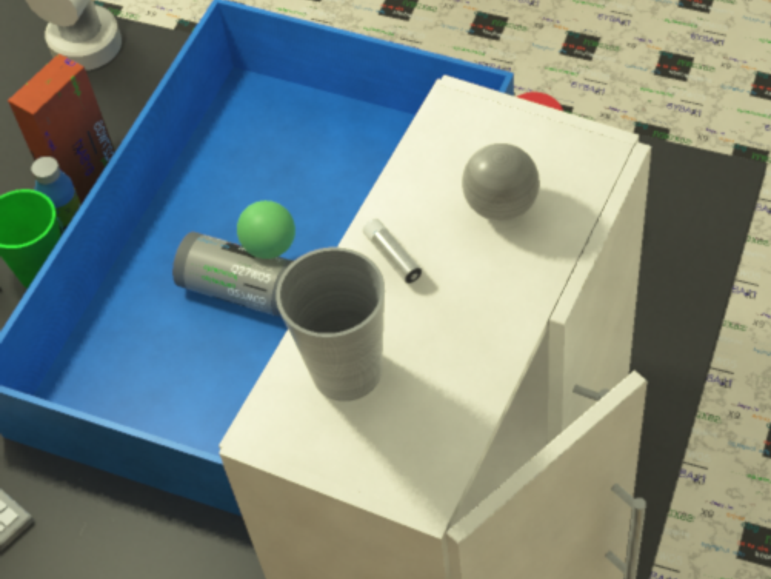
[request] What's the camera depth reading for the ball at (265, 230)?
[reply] ~168.5 centimeters
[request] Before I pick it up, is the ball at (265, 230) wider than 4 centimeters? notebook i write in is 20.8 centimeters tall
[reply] yes
